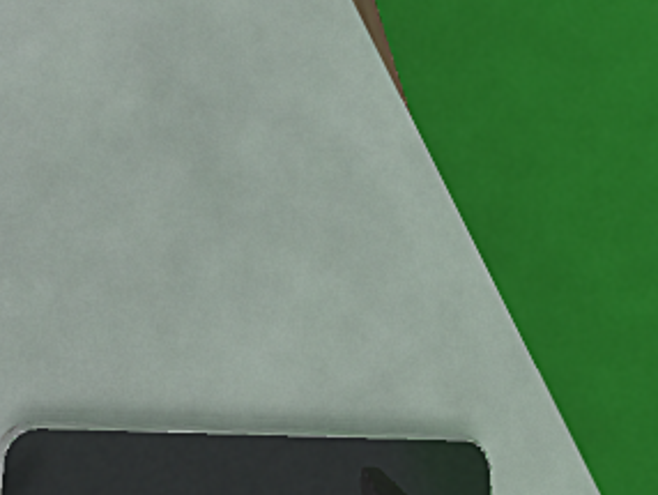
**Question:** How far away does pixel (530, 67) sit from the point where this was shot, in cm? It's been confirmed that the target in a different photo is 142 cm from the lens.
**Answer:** 72.1 cm

